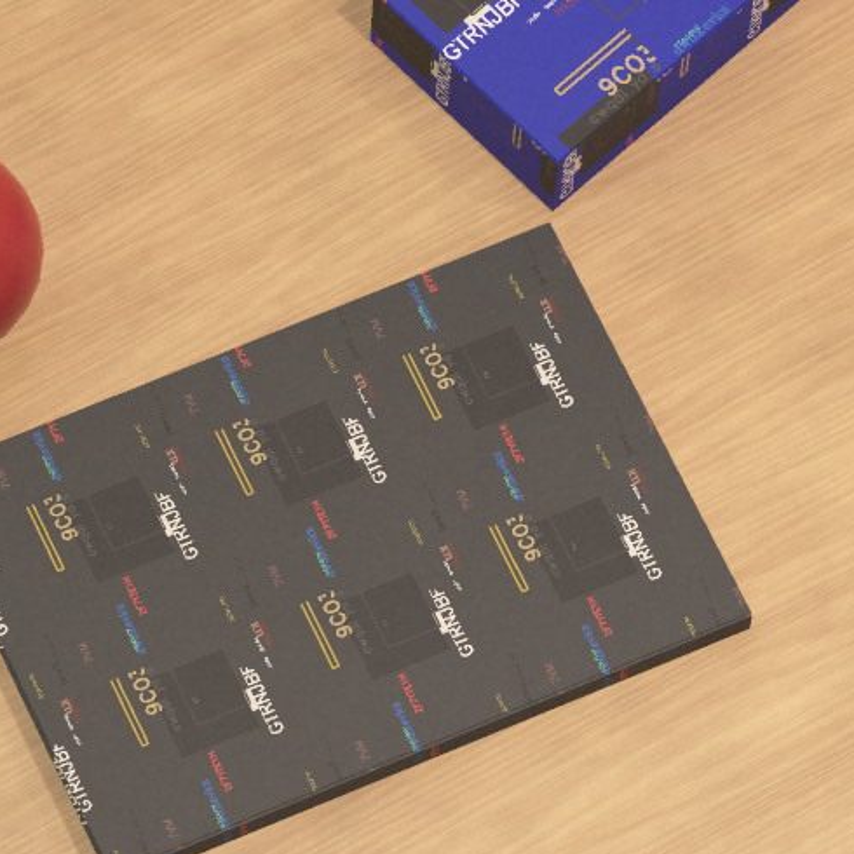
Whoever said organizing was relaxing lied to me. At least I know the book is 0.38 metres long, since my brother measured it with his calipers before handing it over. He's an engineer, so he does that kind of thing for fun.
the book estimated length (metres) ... 0.38
